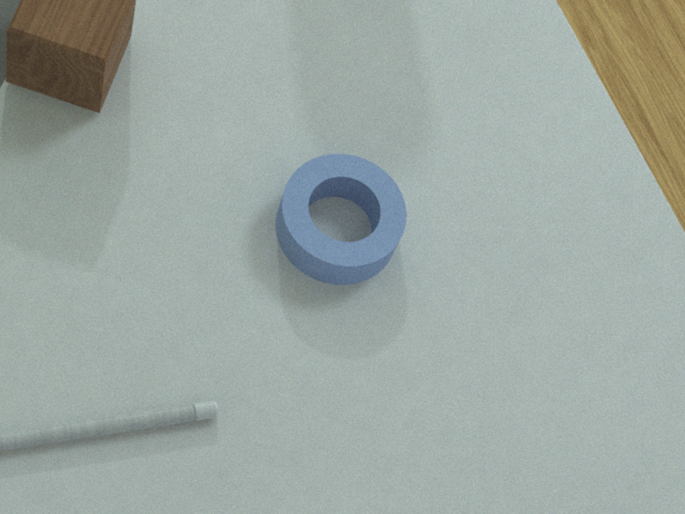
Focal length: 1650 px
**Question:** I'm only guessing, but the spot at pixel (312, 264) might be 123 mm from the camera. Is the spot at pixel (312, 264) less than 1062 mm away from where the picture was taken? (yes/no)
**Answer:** yes

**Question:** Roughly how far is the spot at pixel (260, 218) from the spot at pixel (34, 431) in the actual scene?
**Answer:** 141 mm

